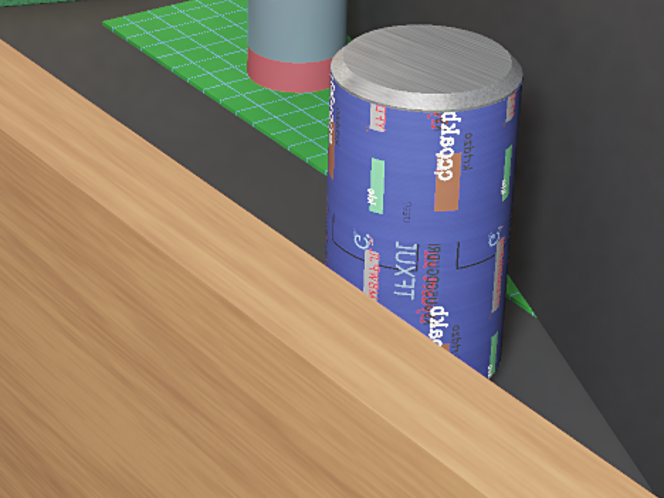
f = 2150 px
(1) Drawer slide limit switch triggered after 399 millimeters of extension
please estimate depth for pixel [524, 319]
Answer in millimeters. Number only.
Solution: 824
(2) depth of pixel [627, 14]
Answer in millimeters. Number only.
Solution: 703
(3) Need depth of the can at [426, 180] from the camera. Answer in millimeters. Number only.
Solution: 722
